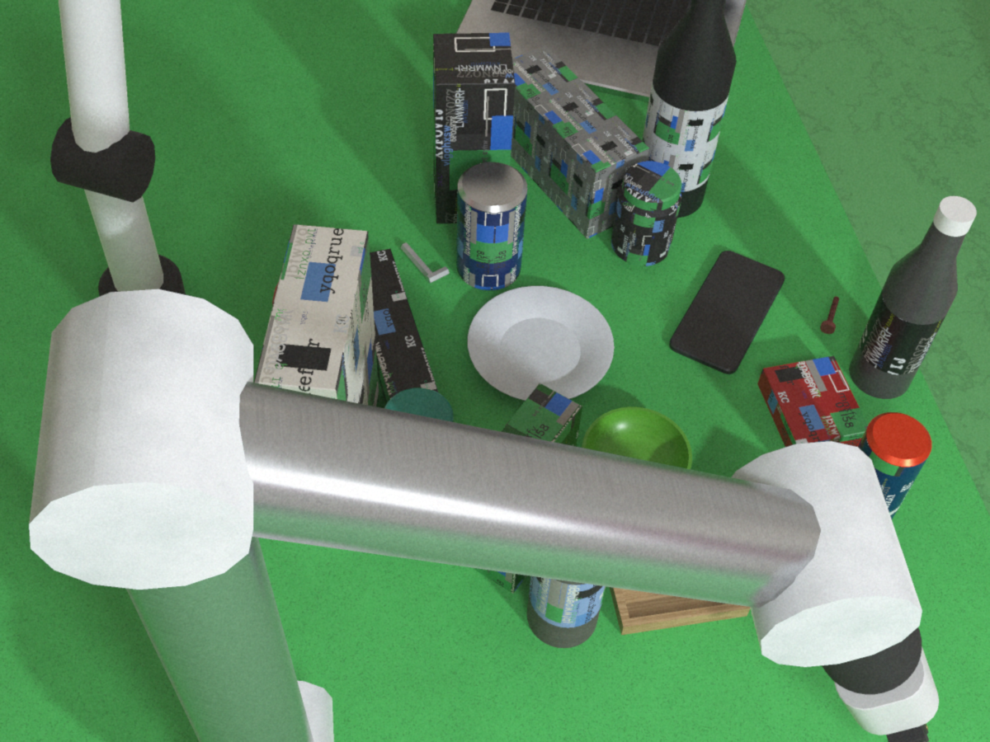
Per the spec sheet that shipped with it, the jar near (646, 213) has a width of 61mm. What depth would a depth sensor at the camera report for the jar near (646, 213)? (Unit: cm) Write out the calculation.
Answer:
Actual size = 6.1 cm (as stated)
Edges: (617, 208), (677, 218)
Size in pixels = sqrt((677 - 617)**2 + (218 - 208)**2) = 61 px
Focal length ~ 1270 px
Depth = focal length * actual size / size in pixels = 1270 * 6.1 / 61 = 127.0 cm
